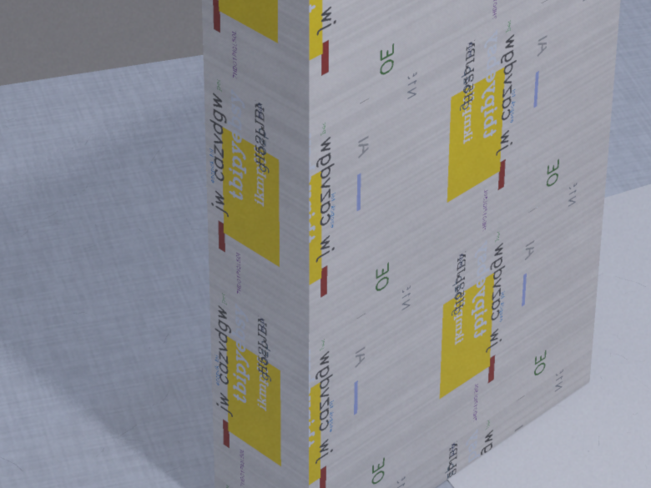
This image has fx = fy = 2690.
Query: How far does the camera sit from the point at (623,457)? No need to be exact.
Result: around 1.22 meters
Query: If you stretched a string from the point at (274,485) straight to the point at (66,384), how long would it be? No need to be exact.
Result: around 0.16 meters
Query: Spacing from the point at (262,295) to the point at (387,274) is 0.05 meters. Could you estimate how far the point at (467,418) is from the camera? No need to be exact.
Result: around 1.14 meters
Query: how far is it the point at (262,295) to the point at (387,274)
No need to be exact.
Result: 0.05 meters
